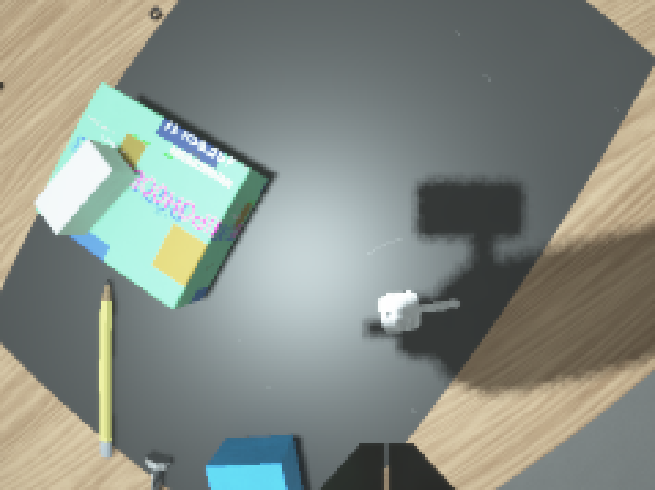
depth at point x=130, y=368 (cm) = 36.6
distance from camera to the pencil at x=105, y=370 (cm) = 35.7
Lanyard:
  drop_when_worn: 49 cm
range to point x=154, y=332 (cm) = 36.3
